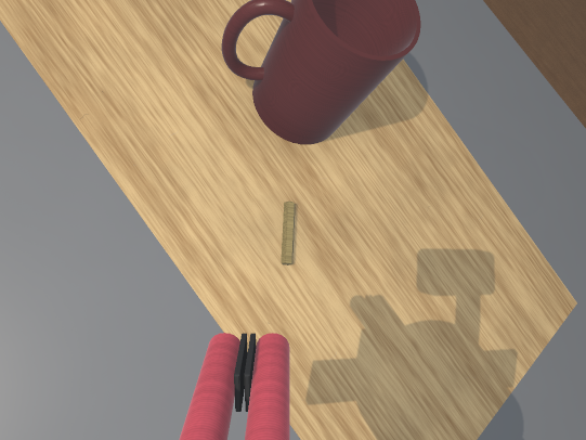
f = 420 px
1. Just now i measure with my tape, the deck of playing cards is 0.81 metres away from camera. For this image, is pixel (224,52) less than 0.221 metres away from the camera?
Nope.
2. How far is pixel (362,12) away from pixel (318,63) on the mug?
Roughly 0.079 metres in a straight line.
